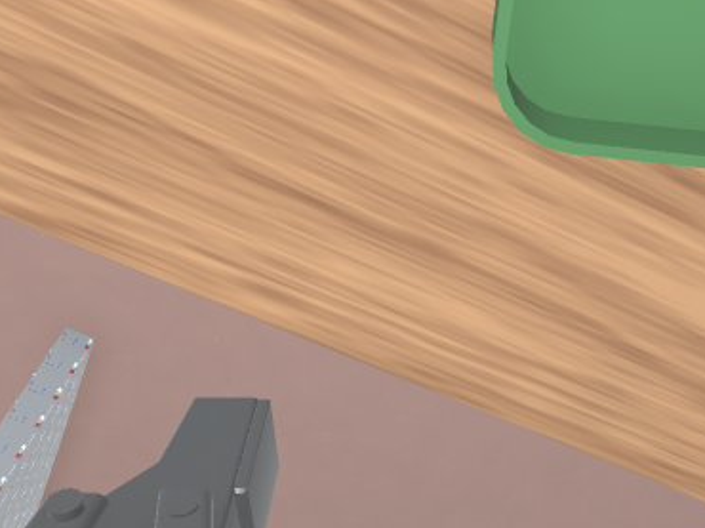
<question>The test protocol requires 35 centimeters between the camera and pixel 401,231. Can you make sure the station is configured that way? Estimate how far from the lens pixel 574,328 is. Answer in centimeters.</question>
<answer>40</answer>
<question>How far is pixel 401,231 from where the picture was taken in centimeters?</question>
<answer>38.7</answer>
